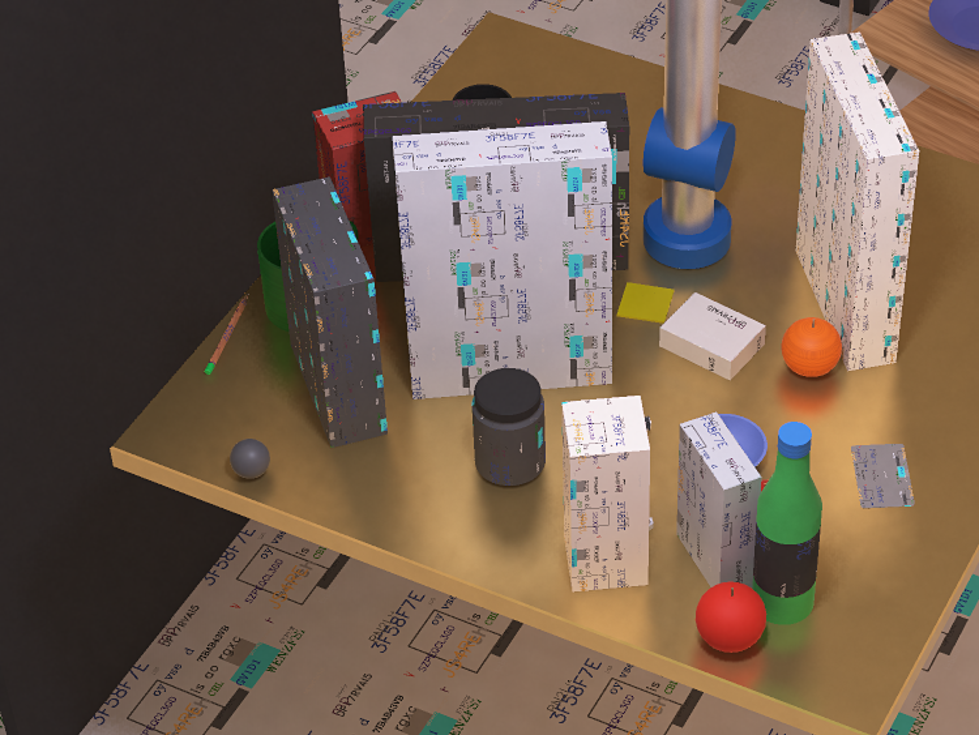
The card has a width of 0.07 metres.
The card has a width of 0.07 metres.
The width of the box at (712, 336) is 0.13 metres.
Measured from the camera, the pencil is 3.66 metres away.
